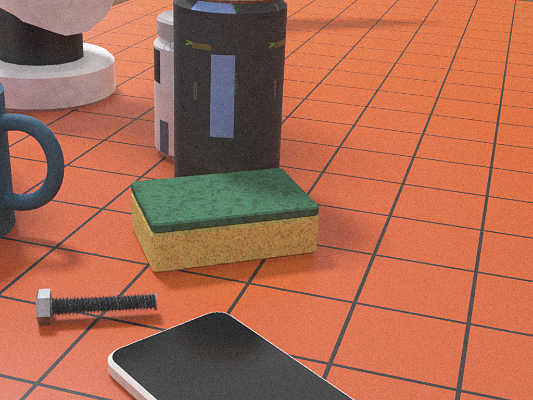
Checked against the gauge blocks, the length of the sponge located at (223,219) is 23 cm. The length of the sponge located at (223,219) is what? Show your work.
Real size ~ 23.0 cm, as given
So the length is 23.0 cm.
